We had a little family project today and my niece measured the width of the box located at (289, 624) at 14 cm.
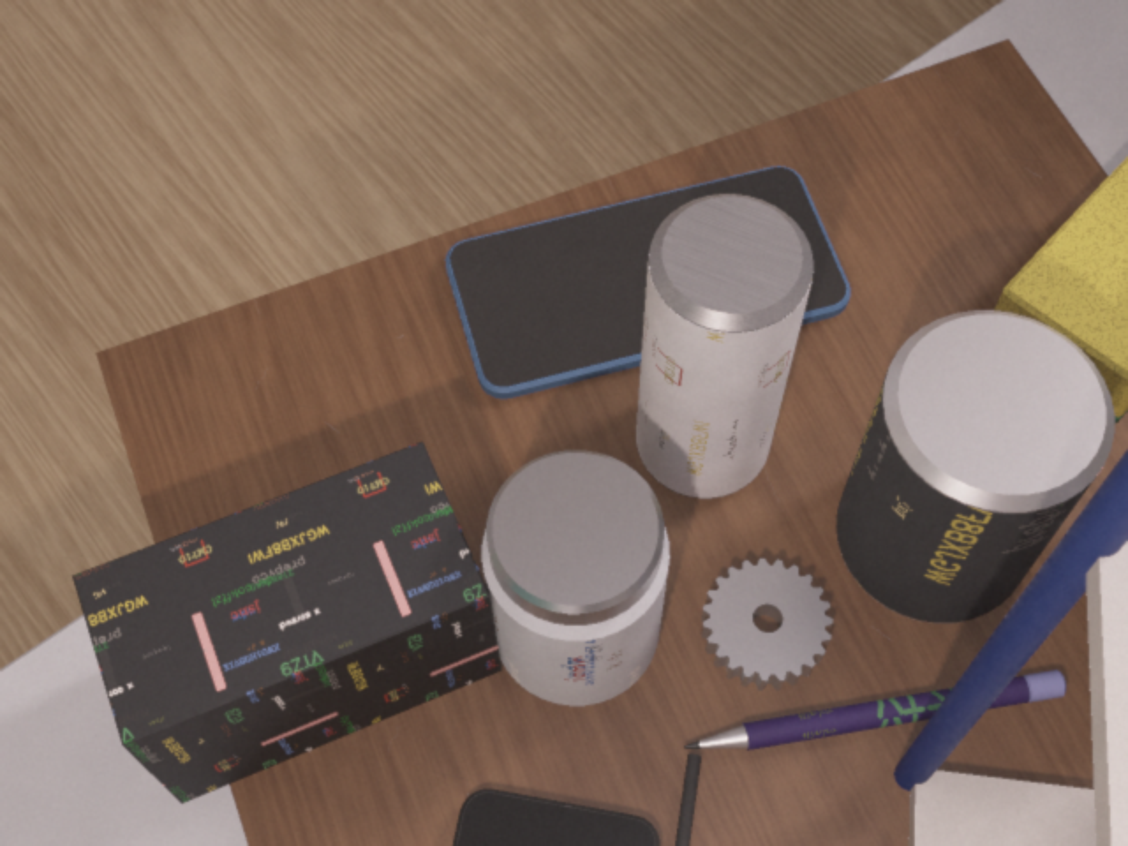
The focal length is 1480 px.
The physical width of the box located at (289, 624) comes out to 14 cm.
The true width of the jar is 6.7 cm.
